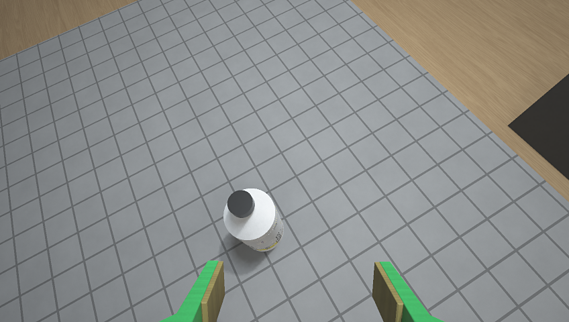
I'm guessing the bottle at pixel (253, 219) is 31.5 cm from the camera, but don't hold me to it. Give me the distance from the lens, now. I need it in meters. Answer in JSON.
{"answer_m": 0.339}
